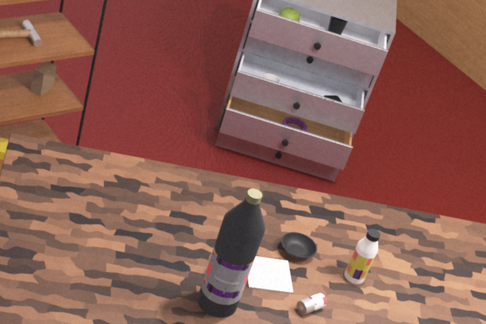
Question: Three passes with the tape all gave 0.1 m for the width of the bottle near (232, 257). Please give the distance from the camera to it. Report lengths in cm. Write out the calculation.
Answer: True size = 10.0 cm (given)
Edge pixels: (214, 246), (254, 259)
Size in pixels = √((254 − 214)² + (259 − 246)²) = 42 px
Focal length ≈ 1010 px
Distance from the camera = focal length × true size ÷ size in pixels = 1010 × 10.0 ÷ 42 = 240.5 cm
